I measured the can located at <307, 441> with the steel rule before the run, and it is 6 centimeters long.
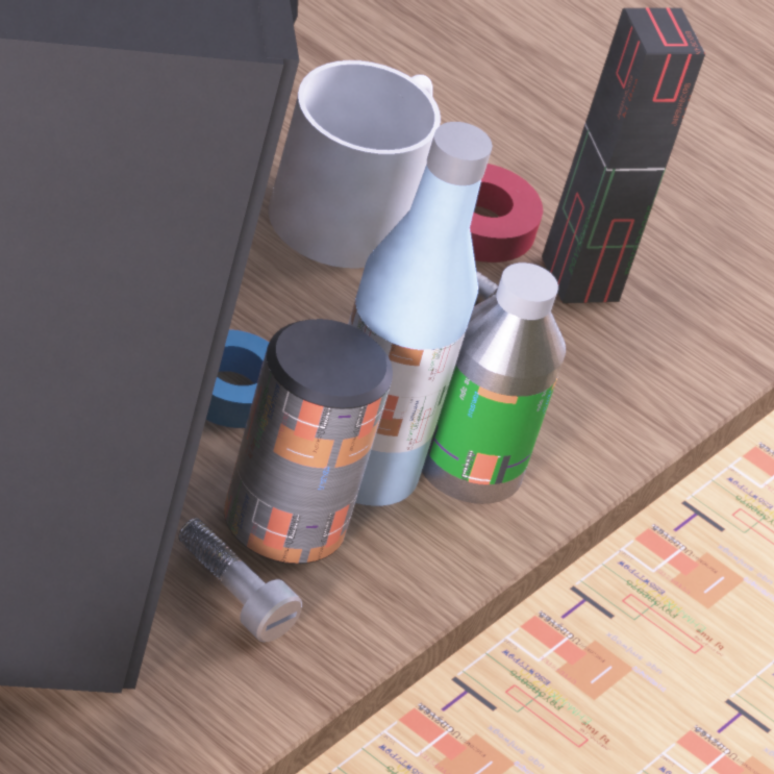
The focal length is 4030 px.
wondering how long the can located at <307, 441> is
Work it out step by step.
True span ≈ 6.0 cm (your figure)
There's nothing to calculate: the length is 6.0 cm.
